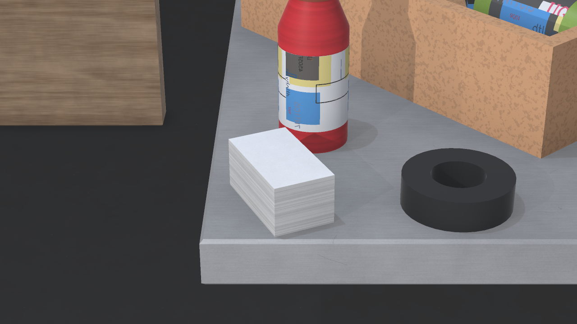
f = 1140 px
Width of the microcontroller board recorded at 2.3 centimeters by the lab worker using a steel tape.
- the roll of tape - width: 6.3 centimeters
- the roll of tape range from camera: 62.4 centimeters
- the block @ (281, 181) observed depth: 62.3 centimeters
